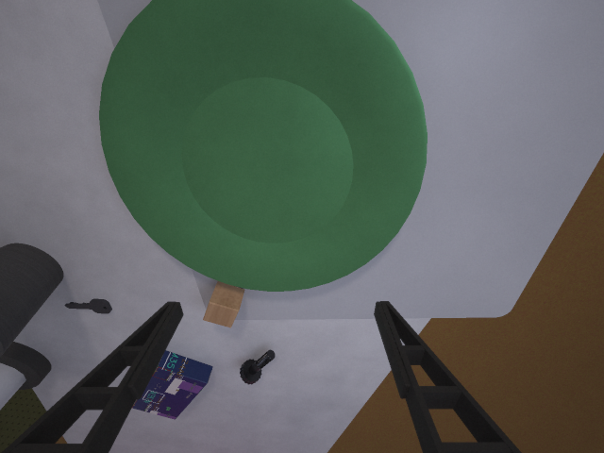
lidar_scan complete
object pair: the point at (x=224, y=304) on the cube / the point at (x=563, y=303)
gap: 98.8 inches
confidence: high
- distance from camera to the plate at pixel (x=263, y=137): 10.1 inches
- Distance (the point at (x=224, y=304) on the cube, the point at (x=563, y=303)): 98.8 inches
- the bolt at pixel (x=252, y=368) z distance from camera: 17.7 inches
